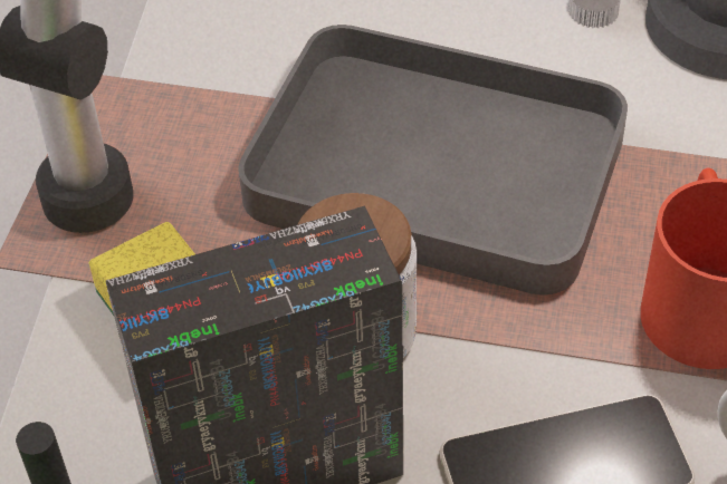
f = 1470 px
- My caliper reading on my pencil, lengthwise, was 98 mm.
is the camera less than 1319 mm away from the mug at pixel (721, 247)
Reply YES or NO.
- YES
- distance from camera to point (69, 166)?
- Approximately 1074 mm.
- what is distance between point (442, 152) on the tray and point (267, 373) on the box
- Around 370 mm.
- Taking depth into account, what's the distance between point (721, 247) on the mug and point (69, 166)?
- They're about 475 mm apart.
